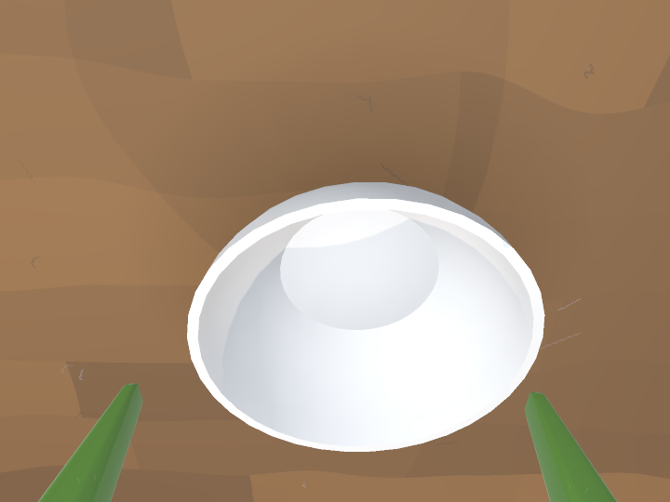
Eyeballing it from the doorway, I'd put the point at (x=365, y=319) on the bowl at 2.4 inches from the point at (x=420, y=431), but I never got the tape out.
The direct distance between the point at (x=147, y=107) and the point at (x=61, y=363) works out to 4.6 inches.
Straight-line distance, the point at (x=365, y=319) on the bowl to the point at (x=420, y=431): 1.7 inches.
